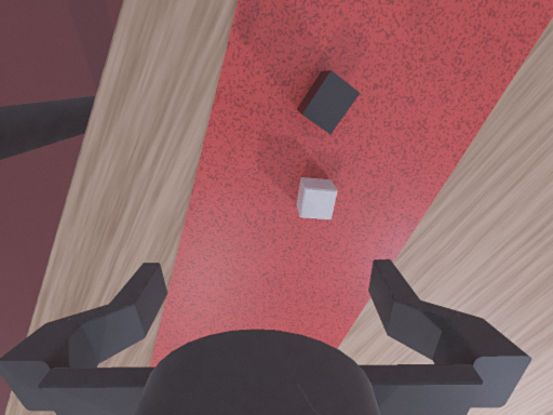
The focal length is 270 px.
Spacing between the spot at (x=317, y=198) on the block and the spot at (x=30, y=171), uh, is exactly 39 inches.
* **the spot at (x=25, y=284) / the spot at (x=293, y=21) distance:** 51 inches
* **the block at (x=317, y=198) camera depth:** 7 inches
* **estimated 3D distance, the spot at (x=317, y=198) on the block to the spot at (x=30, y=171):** 39 inches
